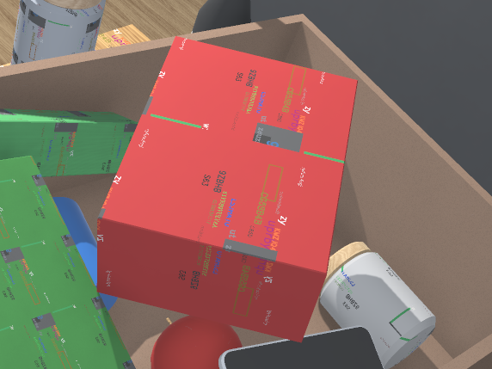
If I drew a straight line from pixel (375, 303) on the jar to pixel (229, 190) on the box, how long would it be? 24.2 cm
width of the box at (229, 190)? 15.8 cm
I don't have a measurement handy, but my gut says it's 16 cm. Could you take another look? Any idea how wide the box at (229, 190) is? 15.8 cm
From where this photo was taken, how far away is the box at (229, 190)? 57.2 cm
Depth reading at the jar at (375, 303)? 74.8 cm
